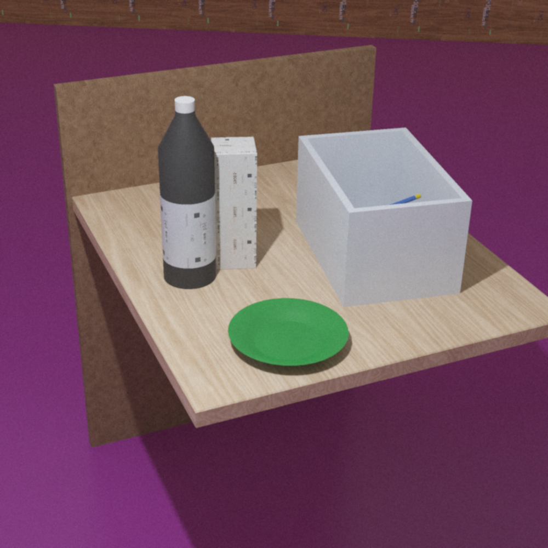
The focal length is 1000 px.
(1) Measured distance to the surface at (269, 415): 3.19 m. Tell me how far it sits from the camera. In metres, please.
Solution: That's 3.19 m.
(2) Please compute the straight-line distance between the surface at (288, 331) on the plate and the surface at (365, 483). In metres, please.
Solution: Straight line: 1 m.
